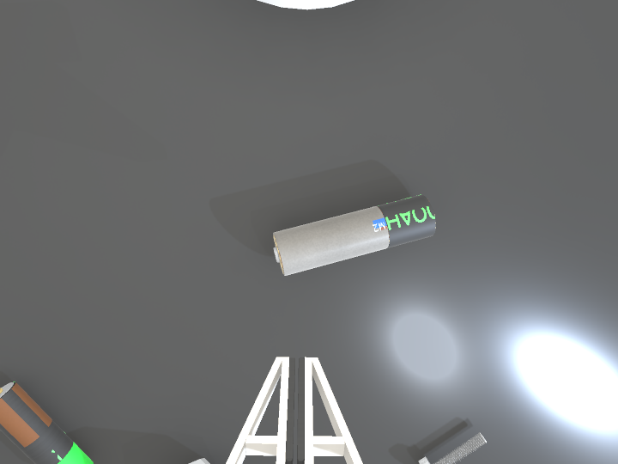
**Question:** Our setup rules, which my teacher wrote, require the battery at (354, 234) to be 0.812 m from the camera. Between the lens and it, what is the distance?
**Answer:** ~0.171 m

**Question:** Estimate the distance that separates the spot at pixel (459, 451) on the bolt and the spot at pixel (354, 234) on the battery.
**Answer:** ~0.135 m

